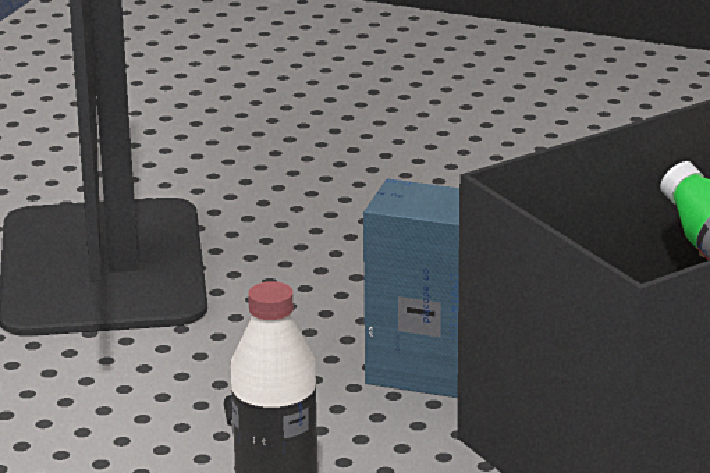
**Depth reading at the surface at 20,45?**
Approximately 2.34 m

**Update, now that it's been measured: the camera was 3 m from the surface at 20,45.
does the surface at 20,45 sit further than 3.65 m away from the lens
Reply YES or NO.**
NO

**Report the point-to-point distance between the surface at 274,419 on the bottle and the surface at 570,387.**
Approximately 0.26 m

